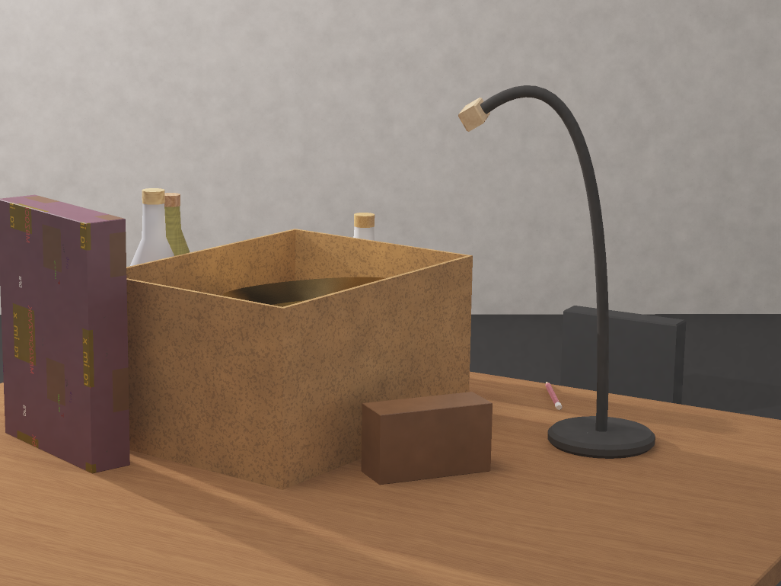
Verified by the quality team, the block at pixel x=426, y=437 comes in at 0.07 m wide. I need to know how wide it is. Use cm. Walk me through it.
Actual span = 7.0 cm (your figure)
Answer: 7.0 cm
